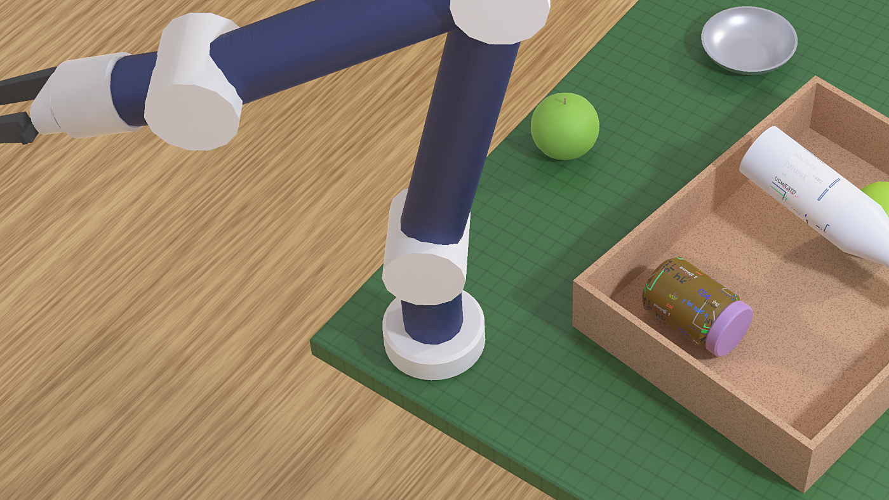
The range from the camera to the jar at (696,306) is 175 cm.
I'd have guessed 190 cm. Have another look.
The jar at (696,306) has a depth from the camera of 175 cm.
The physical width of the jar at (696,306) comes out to 6 cm.
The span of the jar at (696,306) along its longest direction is 11 cm.
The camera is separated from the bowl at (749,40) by 208 cm.
